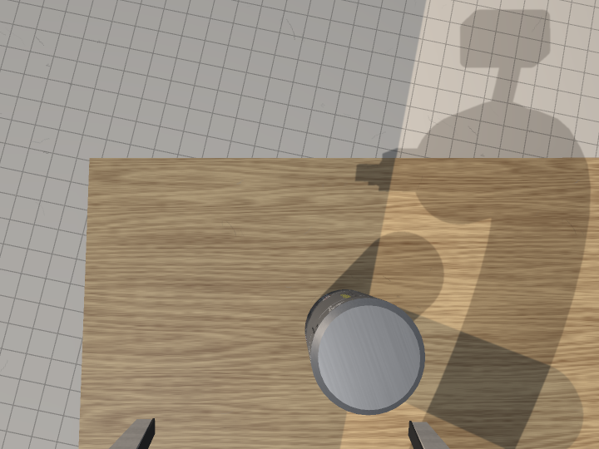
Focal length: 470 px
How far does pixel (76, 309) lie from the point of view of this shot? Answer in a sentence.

The distance from the camera to pixel (76, 309) is 38.6 cm.

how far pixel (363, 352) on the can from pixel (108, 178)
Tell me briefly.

Straight-line distance, pixel (363, 352) on the can to pixel (108, 178): 26.1 cm.

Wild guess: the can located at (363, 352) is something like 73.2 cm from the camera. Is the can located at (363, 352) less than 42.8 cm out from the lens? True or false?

true

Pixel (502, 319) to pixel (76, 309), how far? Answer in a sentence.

The Euclidean distance from pixel (502, 319) to pixel (76, 309) measures 35.1 cm.

